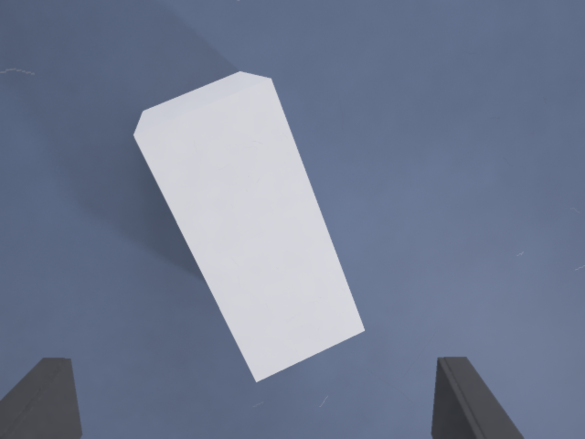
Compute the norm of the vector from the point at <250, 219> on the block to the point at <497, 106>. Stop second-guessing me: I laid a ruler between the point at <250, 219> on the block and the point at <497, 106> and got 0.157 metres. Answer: 0.157 metres, as you mentioned.
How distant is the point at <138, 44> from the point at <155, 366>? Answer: 0.153 metres
